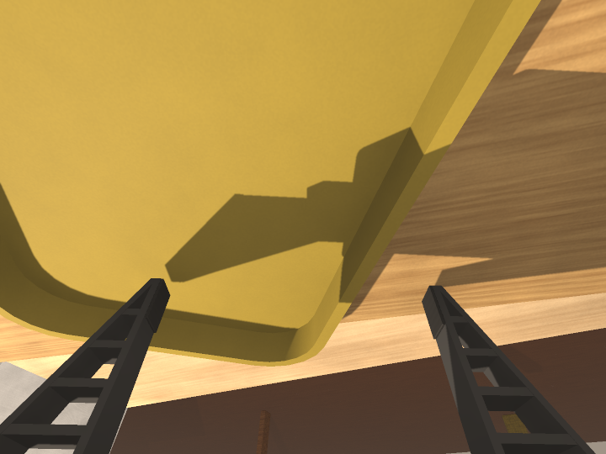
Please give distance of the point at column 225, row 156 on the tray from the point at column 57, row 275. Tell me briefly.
Somewhere around 103 millimeters.
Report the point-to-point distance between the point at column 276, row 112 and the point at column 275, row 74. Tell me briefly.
Roughly 10 millimeters in a straight line.
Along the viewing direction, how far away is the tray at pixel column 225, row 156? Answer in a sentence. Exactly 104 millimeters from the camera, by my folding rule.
The stated value is 104 millimeters.
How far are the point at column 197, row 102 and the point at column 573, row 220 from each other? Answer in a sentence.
I get 140 millimeters.
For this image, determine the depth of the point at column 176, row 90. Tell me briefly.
90 millimeters.
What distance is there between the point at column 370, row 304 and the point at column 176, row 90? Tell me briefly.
Straight line: 127 millimeters.
